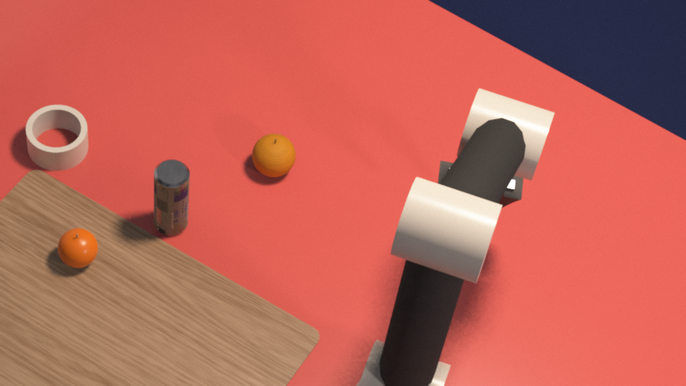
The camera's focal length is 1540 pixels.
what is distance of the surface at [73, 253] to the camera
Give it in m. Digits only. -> 2.29
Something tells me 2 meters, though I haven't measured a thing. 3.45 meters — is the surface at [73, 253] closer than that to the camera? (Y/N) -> Y
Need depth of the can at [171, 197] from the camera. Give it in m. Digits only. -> 2.3
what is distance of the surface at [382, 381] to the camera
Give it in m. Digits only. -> 2.12
